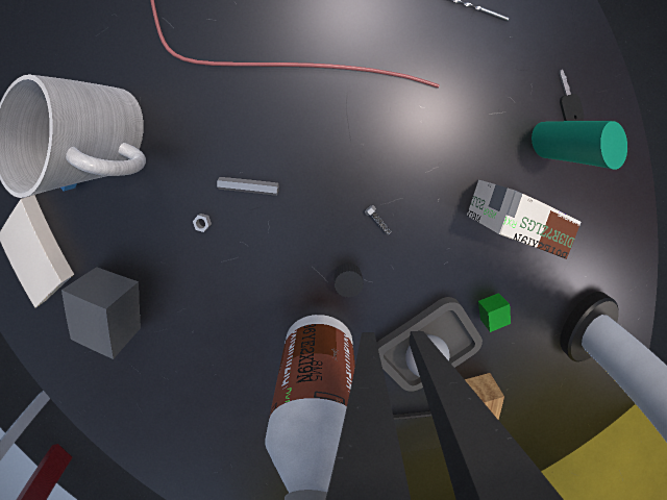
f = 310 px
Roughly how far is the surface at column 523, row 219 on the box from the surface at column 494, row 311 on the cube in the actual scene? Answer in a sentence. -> The Euclidean distance from the surface at column 523, row 219 on the box to the surface at column 494, row 311 on the cube measures 10 centimeters.
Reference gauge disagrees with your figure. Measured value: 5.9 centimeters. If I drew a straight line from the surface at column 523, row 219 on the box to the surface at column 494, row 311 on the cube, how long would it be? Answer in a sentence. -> In the real scene, the surface at column 523, row 219 on the box and the surface at column 494, row 311 on the cube are separated by 5.9 centimeters, point to point.
